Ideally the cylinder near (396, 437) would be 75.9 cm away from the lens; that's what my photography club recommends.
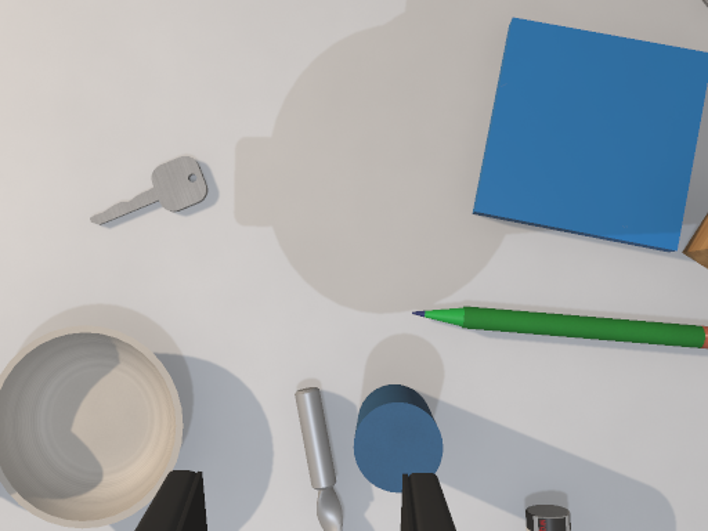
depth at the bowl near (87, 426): 29.3 cm
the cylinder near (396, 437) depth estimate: 24.1 cm
